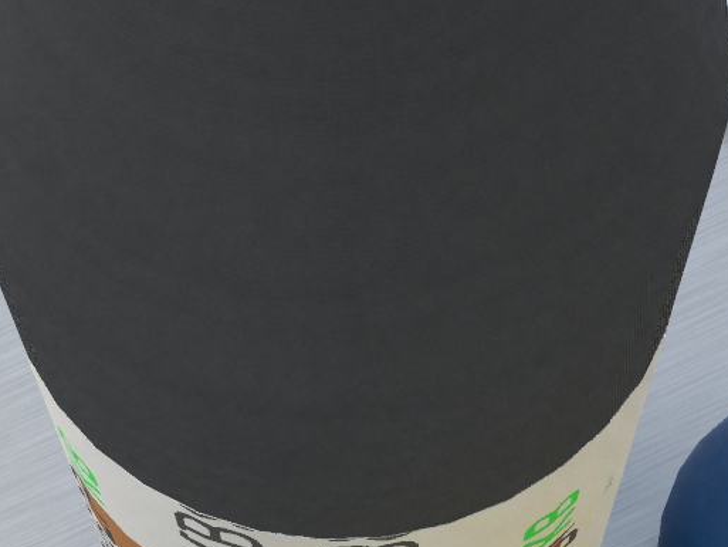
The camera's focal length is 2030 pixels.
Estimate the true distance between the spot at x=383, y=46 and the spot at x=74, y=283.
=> 4.1 cm
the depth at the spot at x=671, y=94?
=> 17.7 cm
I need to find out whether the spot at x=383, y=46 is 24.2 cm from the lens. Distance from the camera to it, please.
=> 15.3 cm
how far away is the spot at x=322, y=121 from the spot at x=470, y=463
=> 5.2 cm
